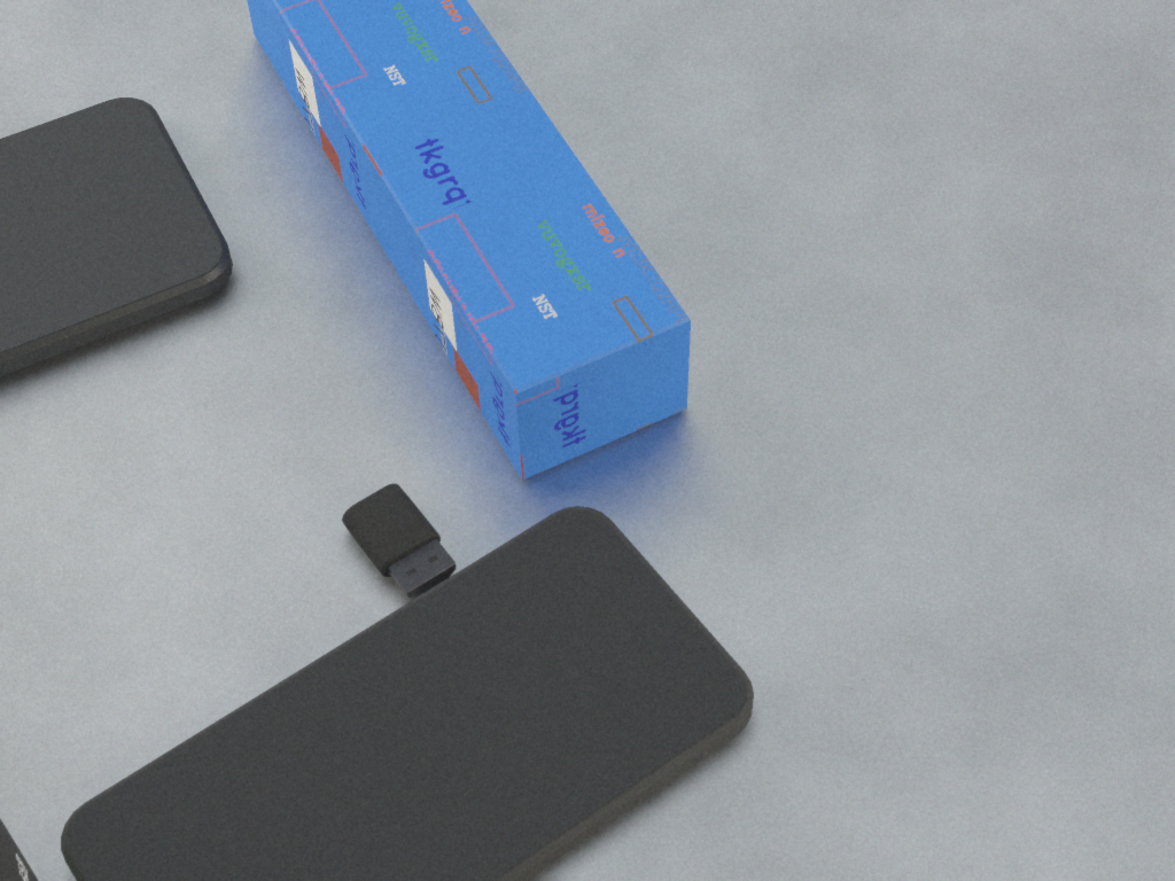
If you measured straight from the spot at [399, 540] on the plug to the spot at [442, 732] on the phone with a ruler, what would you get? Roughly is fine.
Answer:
5 centimeters
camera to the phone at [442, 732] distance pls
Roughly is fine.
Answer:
46 centimeters
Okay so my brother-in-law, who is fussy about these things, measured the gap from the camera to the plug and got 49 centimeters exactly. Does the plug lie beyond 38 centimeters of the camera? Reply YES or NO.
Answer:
YES
